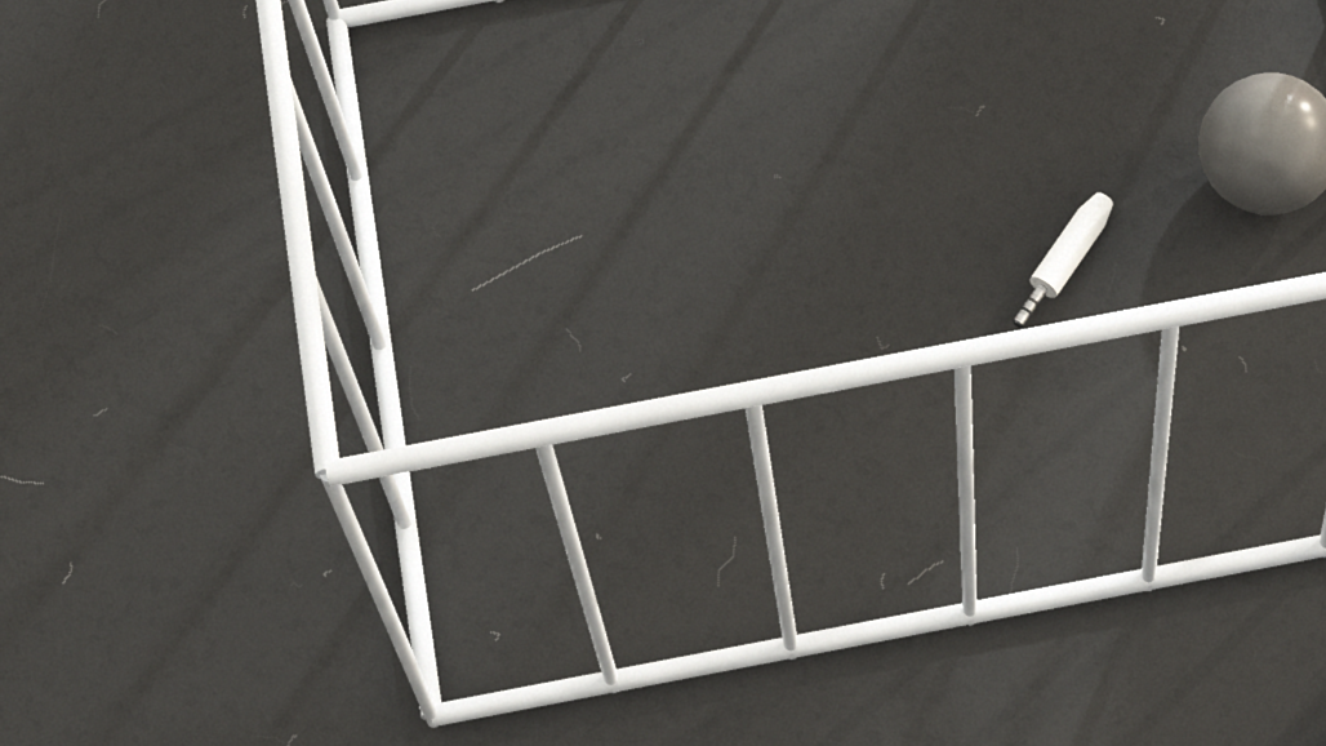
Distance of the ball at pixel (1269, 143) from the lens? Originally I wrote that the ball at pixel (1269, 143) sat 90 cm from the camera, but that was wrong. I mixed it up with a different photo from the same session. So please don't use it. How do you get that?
Physical span ~ 3.9 cm
Edge pixels: (1219, 194), (1320, 94)
Span in pixels = sqrt((1320 - 1219)**2 + (194 - 94)**2) = 142 px
Focal length ~ 3390 px
Distance = focal length * physical span / span in pixels = 3390 * 3.9 / 142 = 93.1 cm
